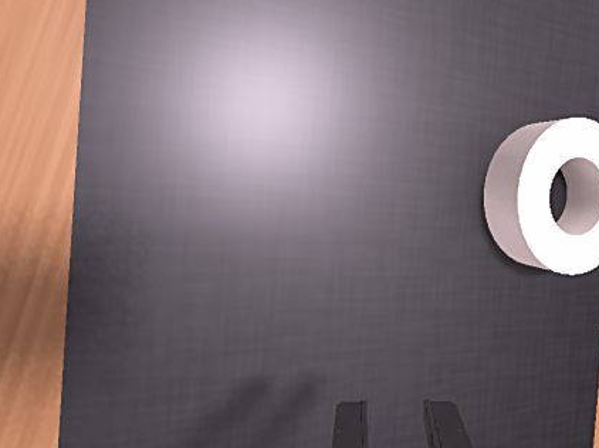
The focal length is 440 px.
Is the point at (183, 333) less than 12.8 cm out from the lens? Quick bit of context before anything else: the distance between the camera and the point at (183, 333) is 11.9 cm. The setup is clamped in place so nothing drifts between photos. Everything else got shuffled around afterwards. yes
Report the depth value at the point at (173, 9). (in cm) 11 cm
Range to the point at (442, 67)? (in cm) 13.3 cm
